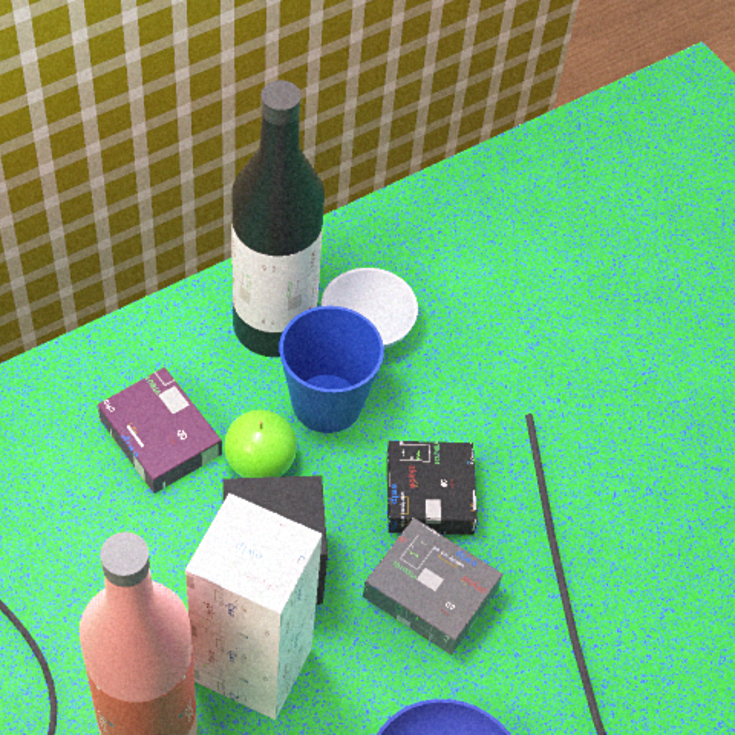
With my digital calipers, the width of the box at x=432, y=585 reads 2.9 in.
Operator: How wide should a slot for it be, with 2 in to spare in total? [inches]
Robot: 4.9 in
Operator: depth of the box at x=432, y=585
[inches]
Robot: around 41.9 in
